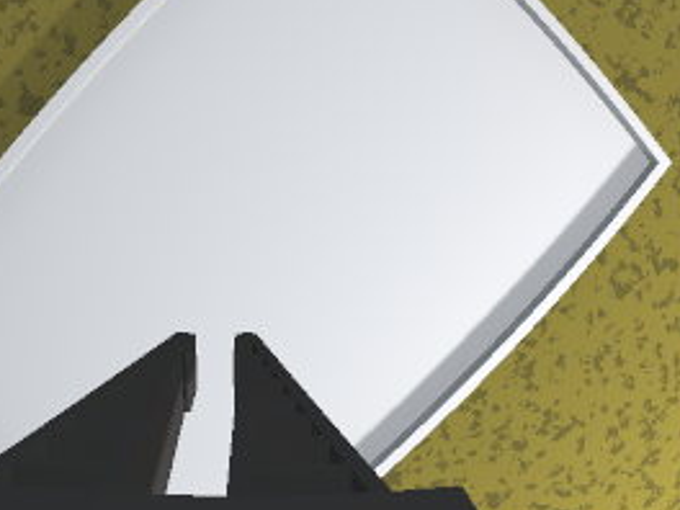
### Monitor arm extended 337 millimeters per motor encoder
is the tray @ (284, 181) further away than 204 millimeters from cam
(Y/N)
Y

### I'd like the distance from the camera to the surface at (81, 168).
about 243 millimeters

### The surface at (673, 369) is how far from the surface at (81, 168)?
about 298 millimeters

